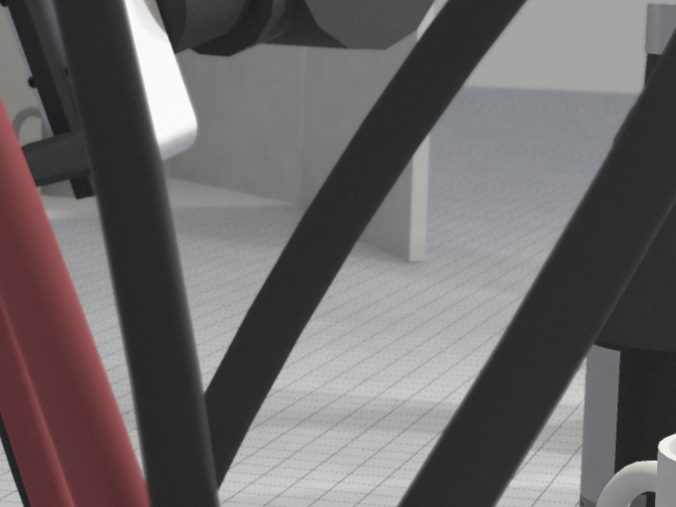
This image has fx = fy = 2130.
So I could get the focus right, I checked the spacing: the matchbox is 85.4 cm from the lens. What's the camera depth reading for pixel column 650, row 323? It's 71.9 cm away.
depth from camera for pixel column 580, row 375 Around 132.2 cm.
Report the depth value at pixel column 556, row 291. The camera is 31 cm from pixel column 556, row 291.
